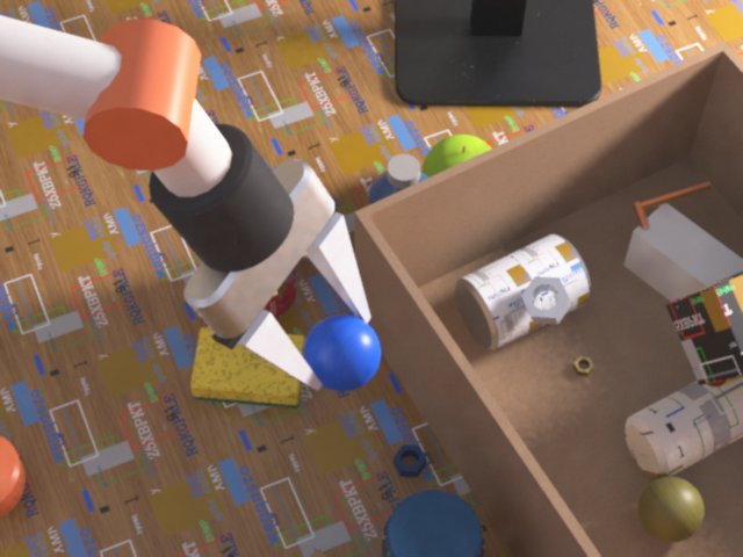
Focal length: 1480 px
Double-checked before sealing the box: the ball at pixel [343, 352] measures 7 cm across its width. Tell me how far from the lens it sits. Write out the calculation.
Physical size ≈ 7.0 cm (as stated)
Edge pixels: (314, 372), (373, 331)
Size in pixels = √((373 − 314)² + (372 − 331)²) = 72 px
Depth = focal length × physical size ÷ size in pixels = 1480 × 7.0 ÷ 72 = 143.9 cm
